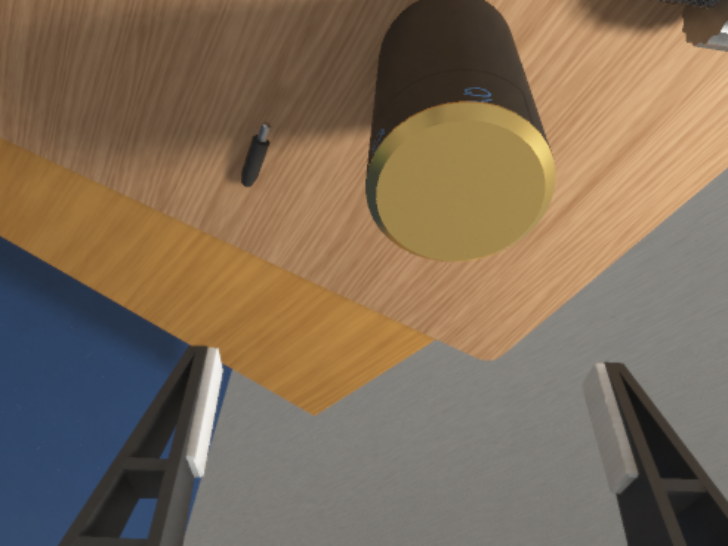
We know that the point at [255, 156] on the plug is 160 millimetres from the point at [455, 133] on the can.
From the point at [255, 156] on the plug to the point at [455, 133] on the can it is 160 millimetres.
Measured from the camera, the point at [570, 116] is 306 millimetres away.
